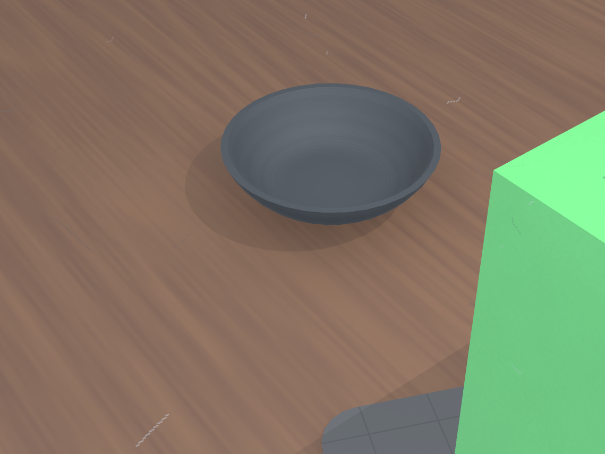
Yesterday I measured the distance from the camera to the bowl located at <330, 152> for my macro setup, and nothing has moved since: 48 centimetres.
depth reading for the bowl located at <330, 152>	48 centimetres
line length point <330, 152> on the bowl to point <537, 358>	28.5 centimetres
